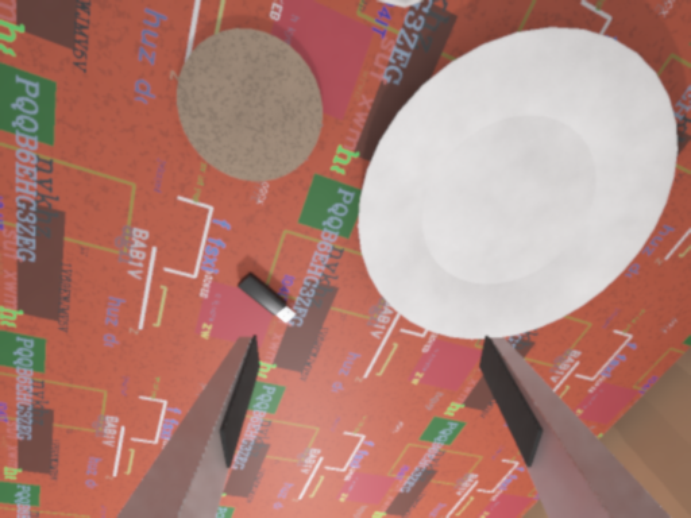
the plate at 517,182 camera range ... 0.28 meters
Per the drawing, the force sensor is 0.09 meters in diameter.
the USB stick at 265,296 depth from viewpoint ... 0.3 meters
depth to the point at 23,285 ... 0.29 meters
